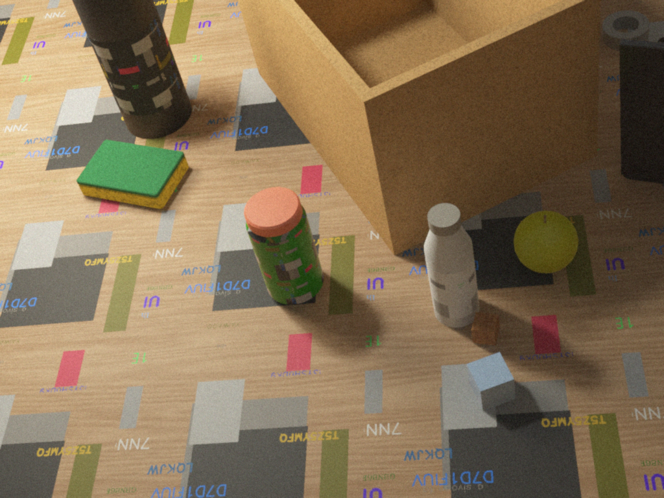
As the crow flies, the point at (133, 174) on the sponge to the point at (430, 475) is 533 mm.
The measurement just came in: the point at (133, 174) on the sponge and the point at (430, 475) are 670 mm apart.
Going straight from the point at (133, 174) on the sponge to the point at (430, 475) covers 670 mm.
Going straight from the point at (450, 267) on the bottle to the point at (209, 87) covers 669 mm.
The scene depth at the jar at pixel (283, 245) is 1294 mm.
